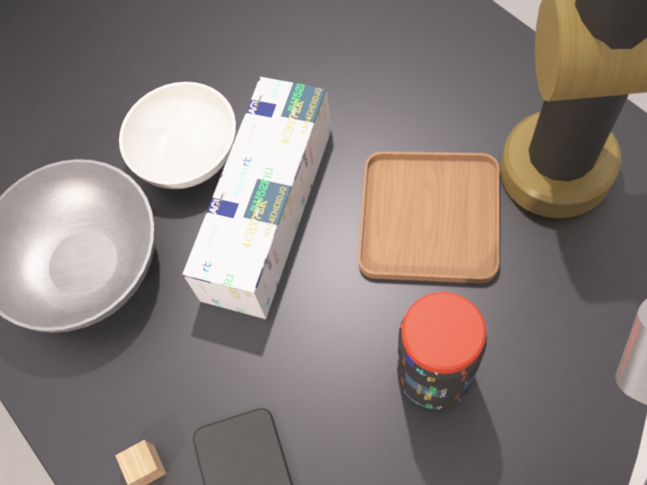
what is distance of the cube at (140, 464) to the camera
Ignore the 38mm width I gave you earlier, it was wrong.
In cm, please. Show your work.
Real span ≈ 3.4 cm
Edges: (123, 473), (158, 455)
Span in pixels = √((158 - 123)² + (473 - 455)²) = 39 px
Focal length ≈ 750 px
Depth = focal length · real span / span in pixels = 750 · 3.4 / 39 = 65.4 cm
